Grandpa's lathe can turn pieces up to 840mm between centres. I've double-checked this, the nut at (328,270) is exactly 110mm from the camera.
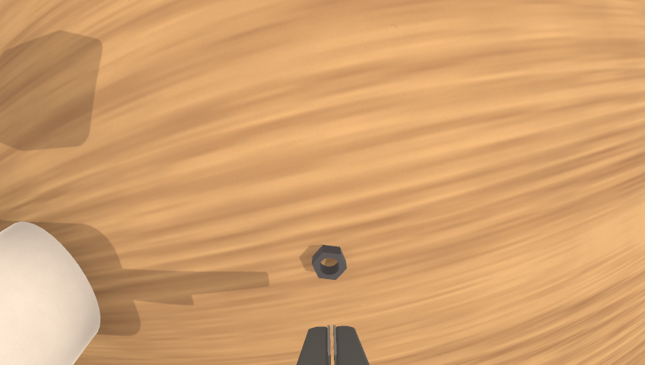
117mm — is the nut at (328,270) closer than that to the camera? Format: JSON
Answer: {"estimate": true}
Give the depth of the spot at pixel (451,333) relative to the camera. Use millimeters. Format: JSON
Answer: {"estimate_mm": 124}
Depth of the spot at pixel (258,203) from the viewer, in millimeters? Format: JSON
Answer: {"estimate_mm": 105}
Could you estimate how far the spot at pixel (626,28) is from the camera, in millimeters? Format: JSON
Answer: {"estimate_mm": 84}
